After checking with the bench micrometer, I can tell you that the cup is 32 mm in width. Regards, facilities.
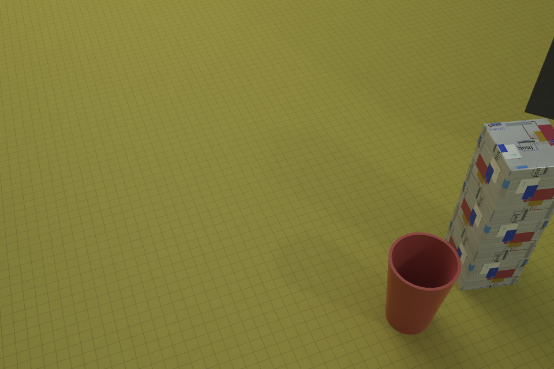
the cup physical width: 32 mm
